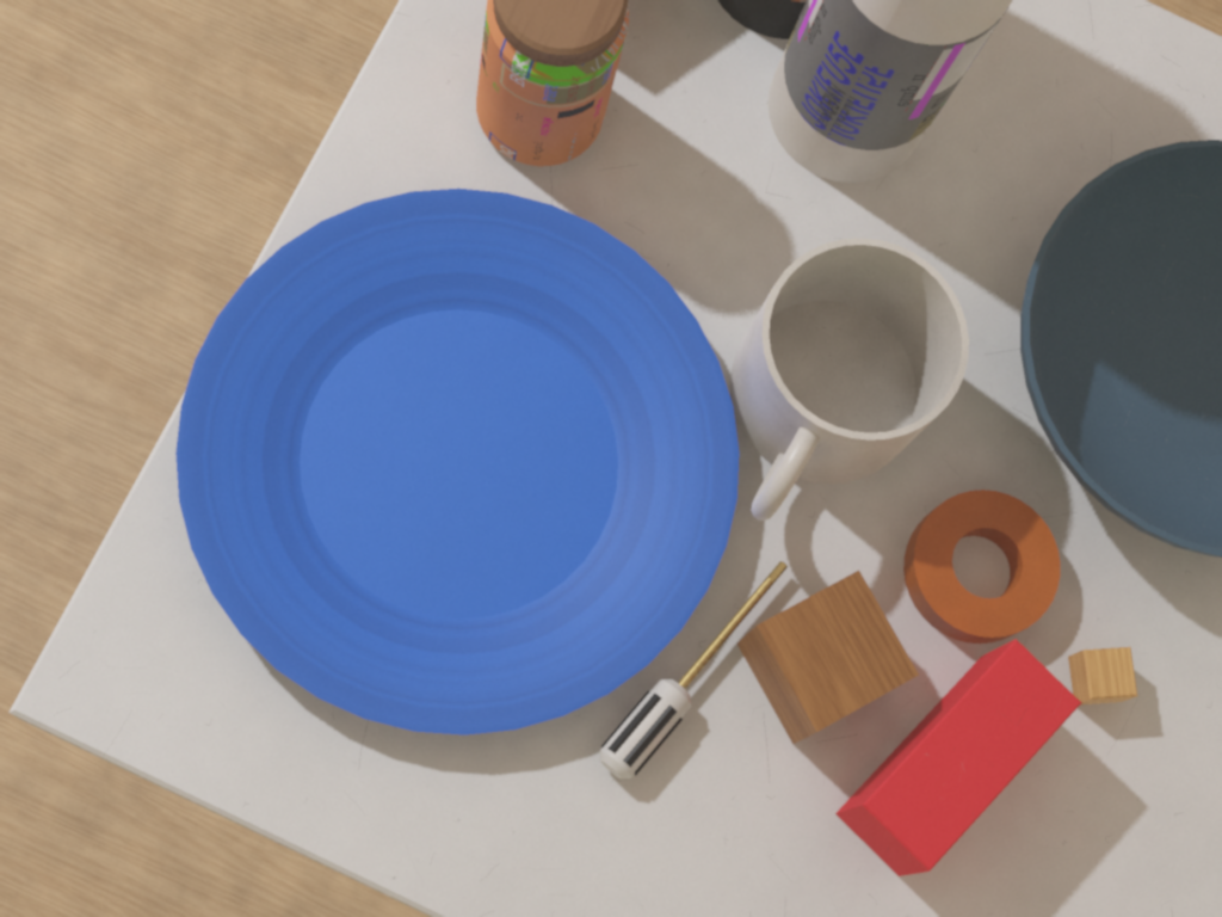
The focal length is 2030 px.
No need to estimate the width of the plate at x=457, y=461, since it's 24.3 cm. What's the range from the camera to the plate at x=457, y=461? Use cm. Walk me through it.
Actual span: about 24.3 cm (as stated)
Edge pixels: (261, 265), (653, 657)
Span in the image = sqrt((653 - 261)^2 + (657 - 265)^2) = 554 px
Distance = focal length * actual span / span in the image = 2030 * 24.3 / 554 = 89.0 cm
